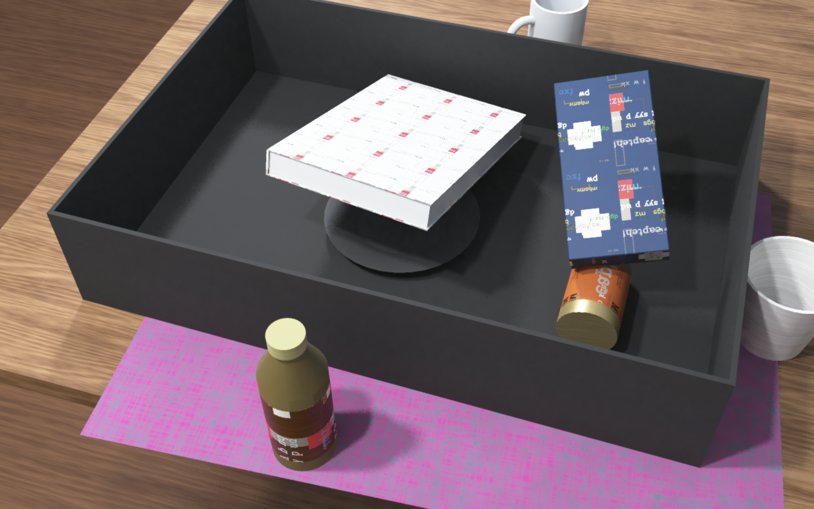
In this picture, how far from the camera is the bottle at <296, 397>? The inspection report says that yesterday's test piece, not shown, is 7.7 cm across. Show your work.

True size ~ 5.5 cm
Edge pixels: (261, 399), (331, 389)
Apparent size = sqrt((331 - 261)**2 + (399 - 389)**2) = 71 px
Focal length ~ 920 px
Depth = focal length * true size / apparent size = 920 * 5.5 / 71 = 71.3 cm
